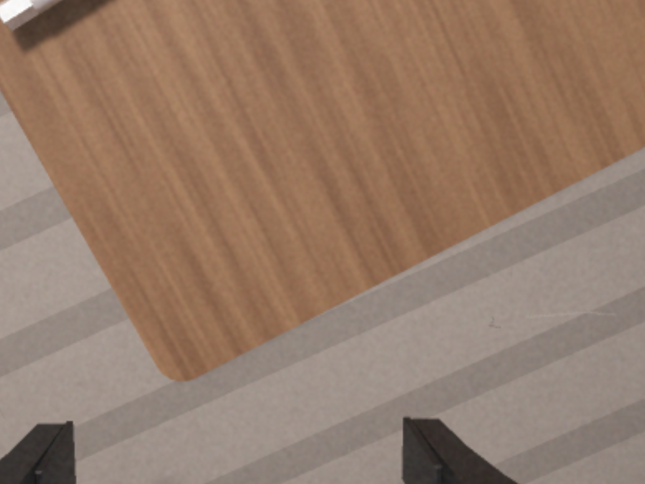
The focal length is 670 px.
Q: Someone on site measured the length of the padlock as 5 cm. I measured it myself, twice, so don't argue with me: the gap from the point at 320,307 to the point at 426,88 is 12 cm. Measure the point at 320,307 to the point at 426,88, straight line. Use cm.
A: 12
